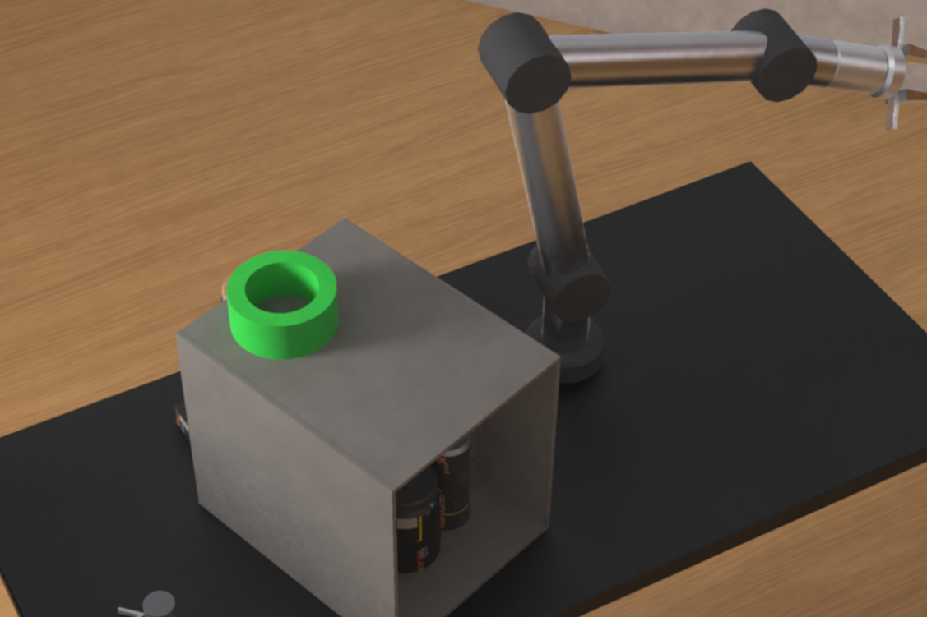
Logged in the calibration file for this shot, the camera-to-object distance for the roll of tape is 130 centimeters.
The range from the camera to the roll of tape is 130 centimeters.
